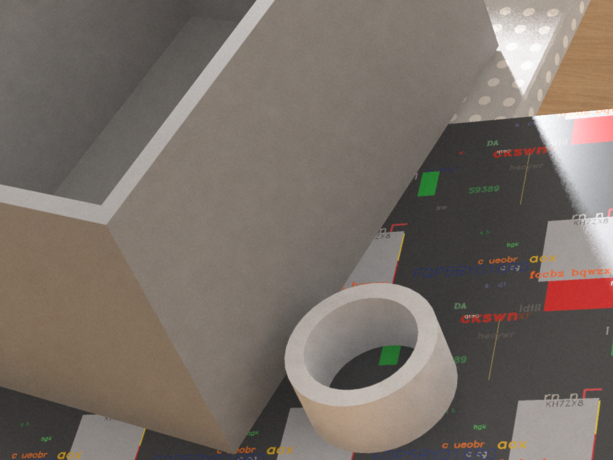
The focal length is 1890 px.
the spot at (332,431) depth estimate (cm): 119
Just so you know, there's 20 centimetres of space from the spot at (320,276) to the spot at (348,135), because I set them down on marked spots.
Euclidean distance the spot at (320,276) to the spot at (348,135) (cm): 20
